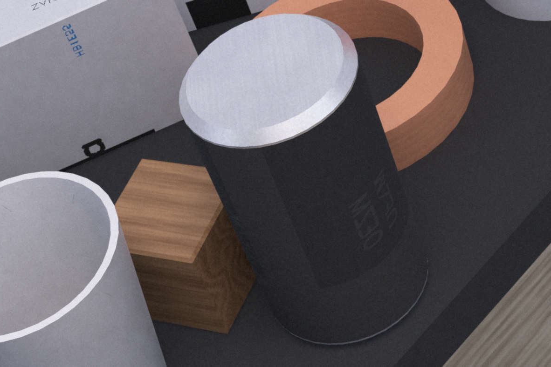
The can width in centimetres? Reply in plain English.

Edge to edge, the can spans 6 centimeters.

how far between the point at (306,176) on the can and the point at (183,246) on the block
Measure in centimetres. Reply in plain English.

The point at (306,176) on the can and the point at (183,246) on the block are 8 centimeters apart.

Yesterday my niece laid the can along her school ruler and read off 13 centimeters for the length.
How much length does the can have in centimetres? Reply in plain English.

The true length of the can, not its pixel size, is 13 centimeters.

